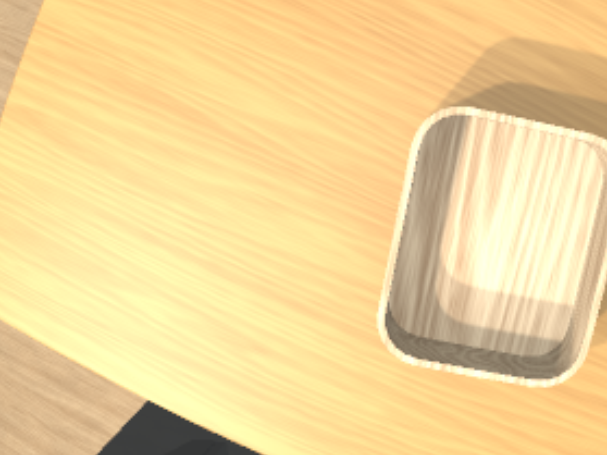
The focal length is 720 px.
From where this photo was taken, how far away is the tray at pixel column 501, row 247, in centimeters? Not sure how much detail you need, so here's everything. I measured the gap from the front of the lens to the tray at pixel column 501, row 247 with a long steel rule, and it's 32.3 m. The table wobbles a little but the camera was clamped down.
About 32.3 cm, going by the photo. Is 32.3 m a typo?
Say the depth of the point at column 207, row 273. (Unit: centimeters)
35.3 cm, roughly.
